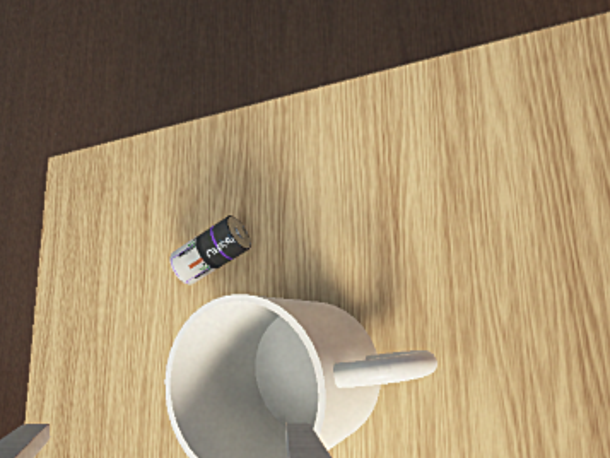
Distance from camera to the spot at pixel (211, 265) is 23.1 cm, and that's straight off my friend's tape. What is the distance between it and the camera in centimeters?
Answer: 23.1
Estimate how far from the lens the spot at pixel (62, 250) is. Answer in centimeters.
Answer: 30.1
